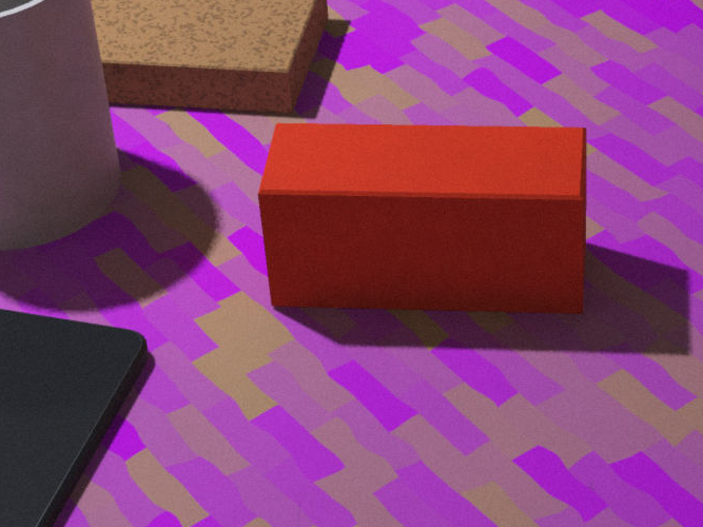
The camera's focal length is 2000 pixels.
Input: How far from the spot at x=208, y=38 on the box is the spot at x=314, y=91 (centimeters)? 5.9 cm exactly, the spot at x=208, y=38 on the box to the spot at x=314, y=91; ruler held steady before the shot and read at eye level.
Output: 5.9
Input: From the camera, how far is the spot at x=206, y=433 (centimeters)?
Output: 81.4
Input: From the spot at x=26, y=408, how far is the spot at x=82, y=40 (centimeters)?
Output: 17
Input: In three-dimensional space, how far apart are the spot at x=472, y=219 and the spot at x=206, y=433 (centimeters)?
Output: 14
